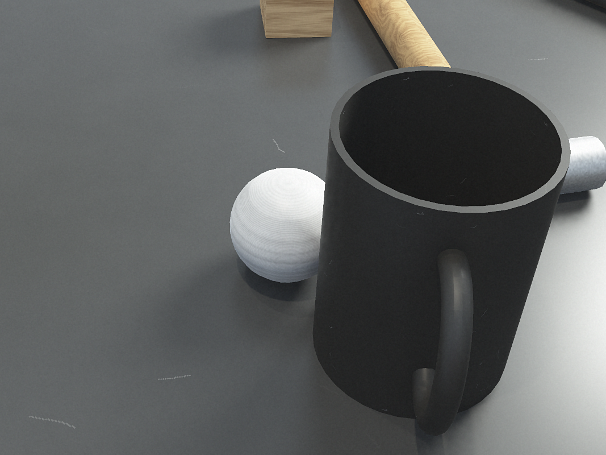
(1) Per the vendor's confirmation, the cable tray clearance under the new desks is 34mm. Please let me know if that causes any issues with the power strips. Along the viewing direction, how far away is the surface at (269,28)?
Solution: about 545mm
